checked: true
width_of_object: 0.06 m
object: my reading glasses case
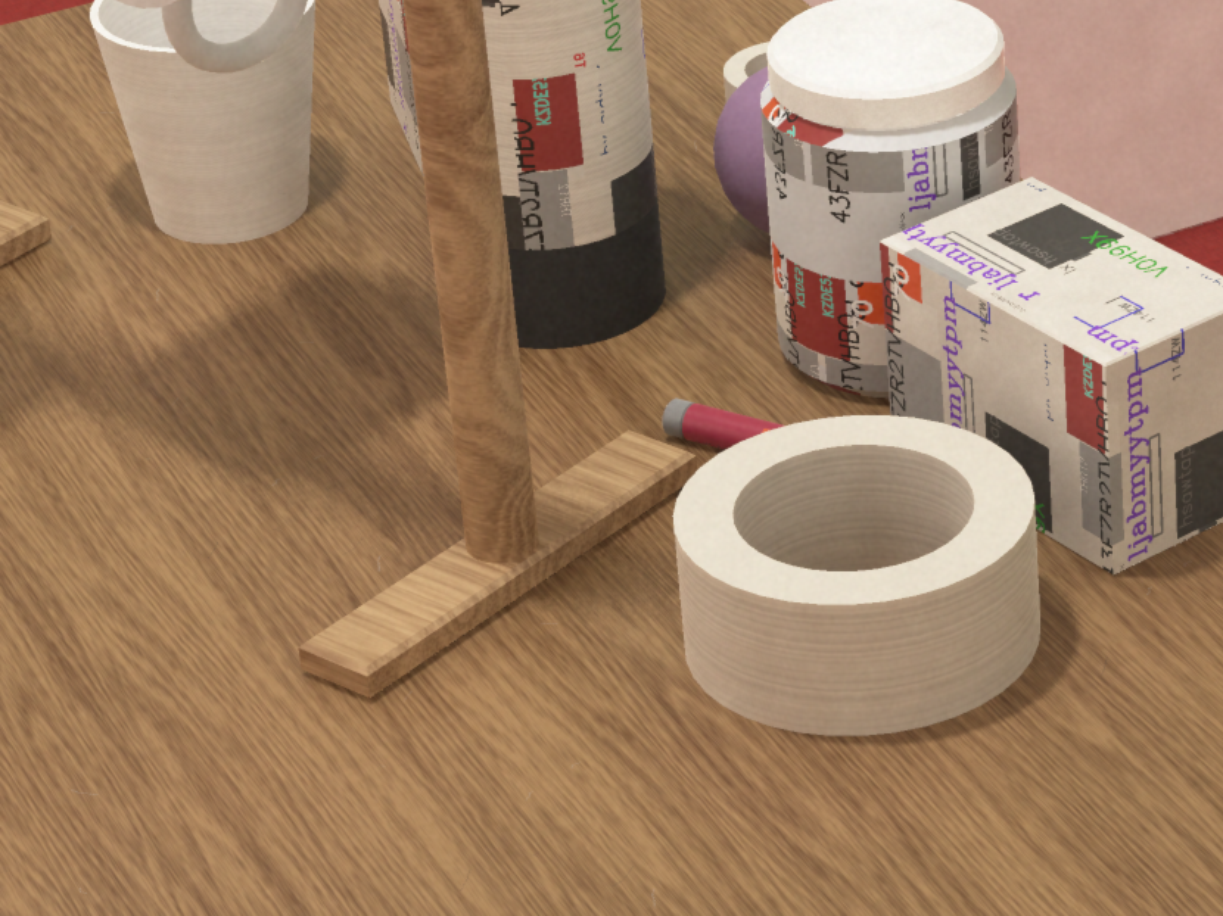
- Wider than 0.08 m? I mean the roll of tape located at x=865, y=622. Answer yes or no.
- Yes.
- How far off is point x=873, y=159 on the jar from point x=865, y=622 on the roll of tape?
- About 0.21 m.
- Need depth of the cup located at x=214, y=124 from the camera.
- Approximately 1.74 m.
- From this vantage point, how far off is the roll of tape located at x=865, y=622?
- About 1.45 m from the camera.
